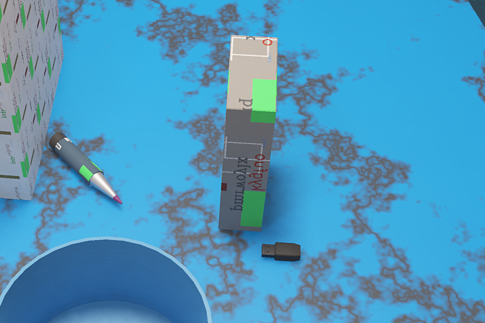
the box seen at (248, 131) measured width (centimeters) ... 4
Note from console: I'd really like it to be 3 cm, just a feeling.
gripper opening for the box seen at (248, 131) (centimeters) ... 4
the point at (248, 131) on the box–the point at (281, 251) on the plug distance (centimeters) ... 14
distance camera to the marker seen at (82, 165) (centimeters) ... 95
